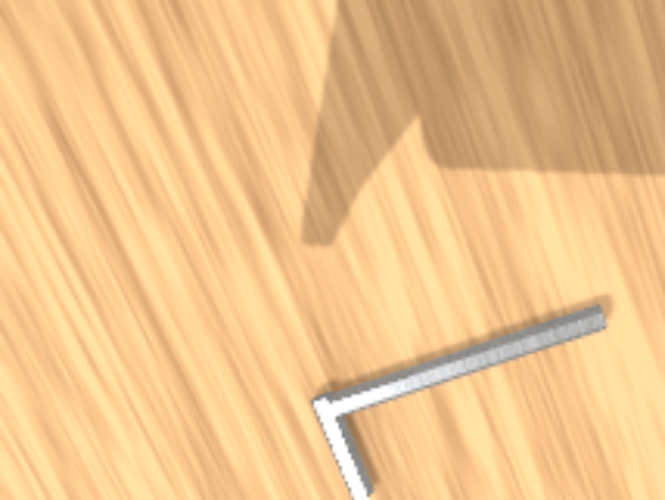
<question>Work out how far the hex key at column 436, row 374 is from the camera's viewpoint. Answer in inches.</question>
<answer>The depth of the hex key at column 436, row 374 is 5.4 in.</answer>
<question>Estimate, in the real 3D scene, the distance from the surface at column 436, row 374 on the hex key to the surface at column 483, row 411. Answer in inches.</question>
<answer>The direct distance between the surface at column 436, row 374 on the hex key and the surface at column 483, row 411 works out to 0.5 in.</answer>
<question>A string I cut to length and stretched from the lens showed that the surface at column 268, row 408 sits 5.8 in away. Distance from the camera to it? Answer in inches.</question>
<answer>The distance between the lens and the surface at column 268, row 408 is 5.8 in.</answer>
